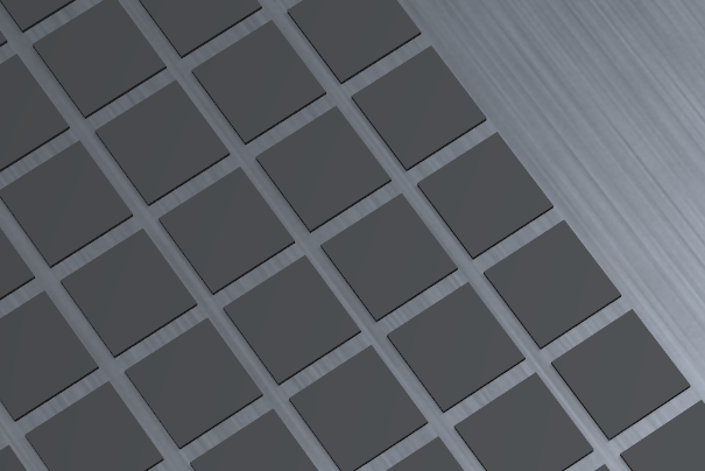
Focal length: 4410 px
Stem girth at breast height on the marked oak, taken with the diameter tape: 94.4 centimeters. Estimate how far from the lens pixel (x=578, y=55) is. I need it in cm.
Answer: About 72.8 centimeters.
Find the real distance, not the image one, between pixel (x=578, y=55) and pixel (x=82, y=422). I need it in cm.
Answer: About 10.3 centimeters.
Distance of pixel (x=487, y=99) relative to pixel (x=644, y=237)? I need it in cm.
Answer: About 3.5 centimeters.
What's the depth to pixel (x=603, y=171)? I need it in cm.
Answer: About 72 centimeters.
